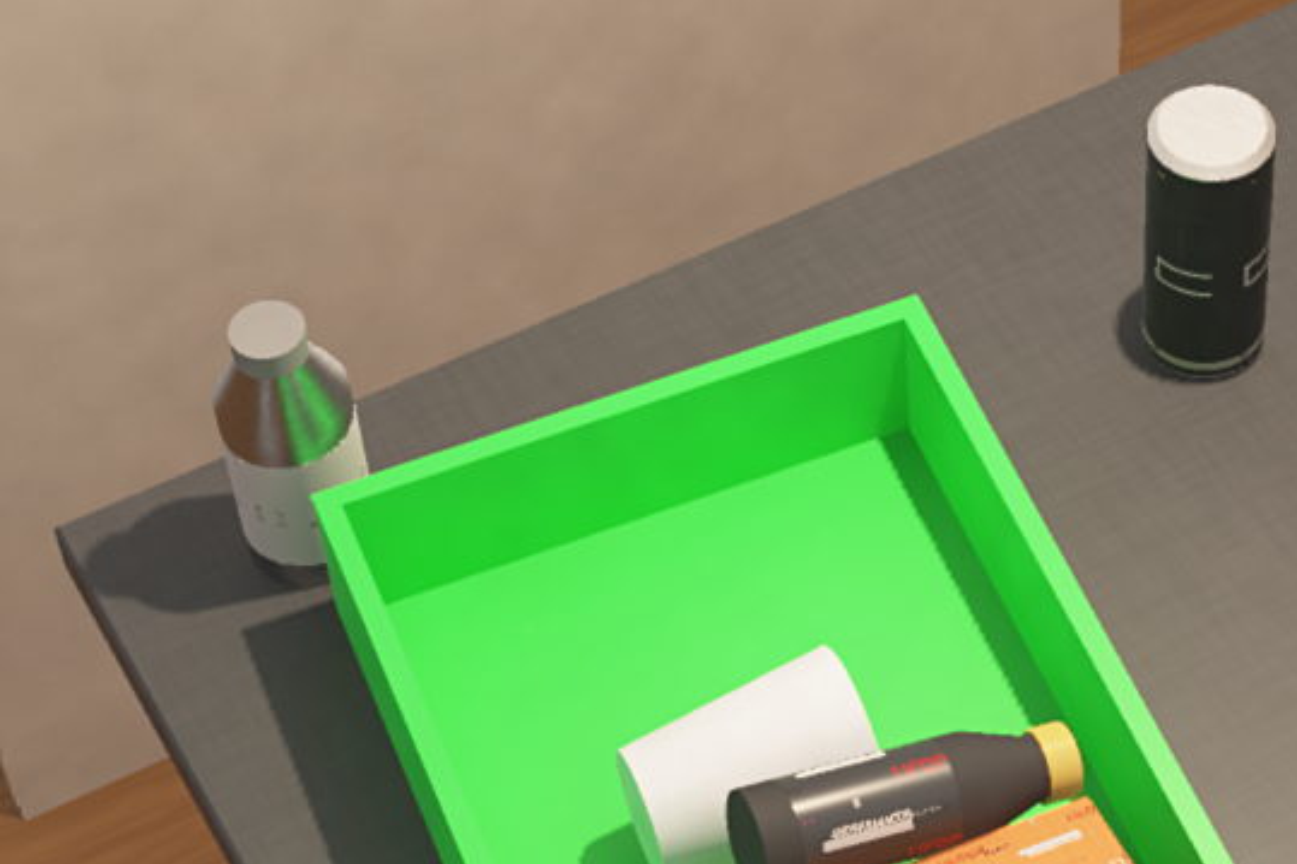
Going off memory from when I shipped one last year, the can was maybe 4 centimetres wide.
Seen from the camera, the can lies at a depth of 171 centimetres.
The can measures 5 centimetres across.
